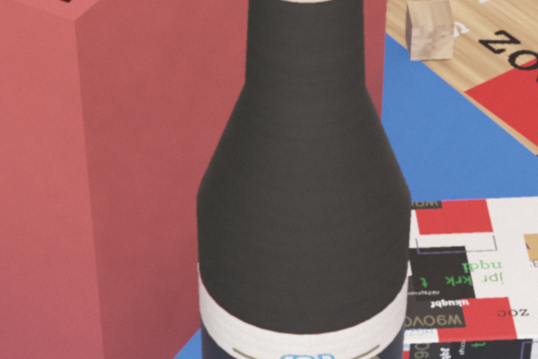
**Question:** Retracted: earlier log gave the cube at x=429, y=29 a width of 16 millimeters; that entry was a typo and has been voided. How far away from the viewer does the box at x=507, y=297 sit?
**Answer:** About 649 millimeters.

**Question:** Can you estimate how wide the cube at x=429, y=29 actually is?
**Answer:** Around 20 millimeters, I'd say.

